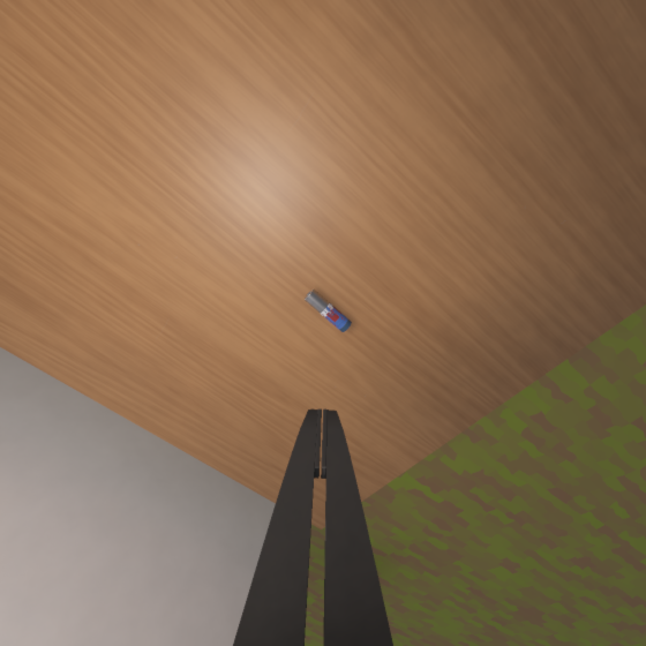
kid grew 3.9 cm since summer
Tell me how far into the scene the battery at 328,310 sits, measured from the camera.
34.6 cm

